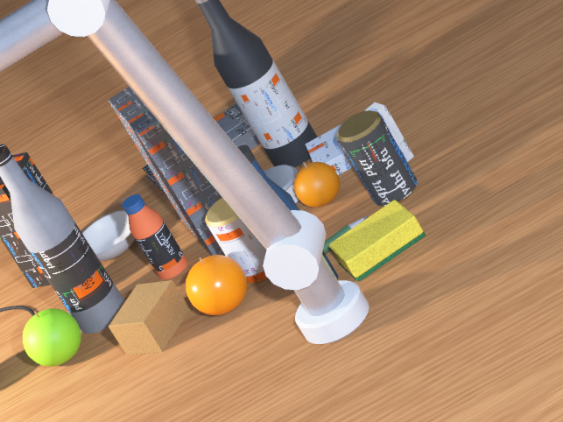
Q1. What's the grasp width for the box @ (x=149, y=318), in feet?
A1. Something like 0.3 feet.

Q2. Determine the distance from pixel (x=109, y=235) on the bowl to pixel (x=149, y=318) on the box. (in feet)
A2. My estimate is 1.2 feet.

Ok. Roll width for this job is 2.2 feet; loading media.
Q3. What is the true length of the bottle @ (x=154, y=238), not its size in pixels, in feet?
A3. Looks like 0.4 feet.

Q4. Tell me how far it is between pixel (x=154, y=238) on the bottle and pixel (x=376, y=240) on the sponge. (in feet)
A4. Roughly 1.3 feet in a straight line.

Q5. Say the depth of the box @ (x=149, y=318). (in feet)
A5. Around 13.5 feet.

